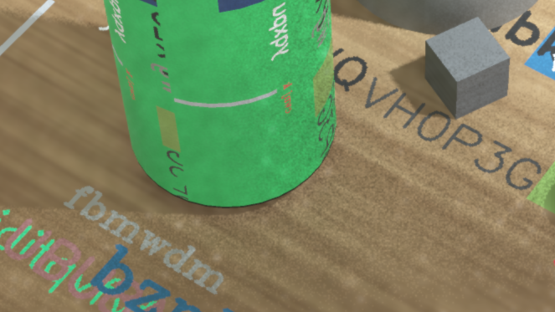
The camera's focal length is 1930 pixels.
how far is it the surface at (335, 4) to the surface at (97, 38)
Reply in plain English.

~8 cm

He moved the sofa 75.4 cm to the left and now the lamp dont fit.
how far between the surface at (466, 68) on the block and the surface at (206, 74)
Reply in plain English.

approx 10.1 cm

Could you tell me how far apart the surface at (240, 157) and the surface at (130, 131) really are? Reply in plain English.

Close to 4.4 cm.

